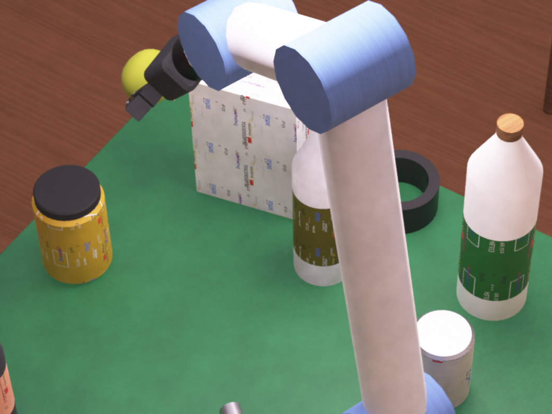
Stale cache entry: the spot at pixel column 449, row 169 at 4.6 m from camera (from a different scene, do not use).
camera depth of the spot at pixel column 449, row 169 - 3.44 m
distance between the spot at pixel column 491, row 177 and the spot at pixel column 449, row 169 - 1.35 m
